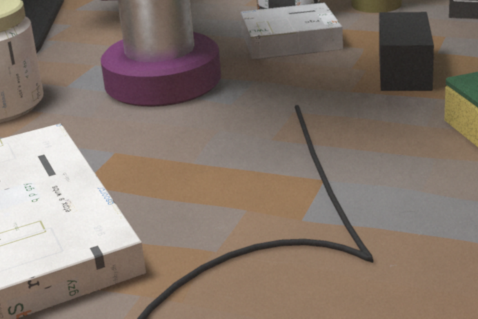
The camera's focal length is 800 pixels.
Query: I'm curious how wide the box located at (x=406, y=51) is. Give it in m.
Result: 0.047 m
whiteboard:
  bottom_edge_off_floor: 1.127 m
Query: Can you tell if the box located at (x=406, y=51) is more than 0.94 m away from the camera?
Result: No
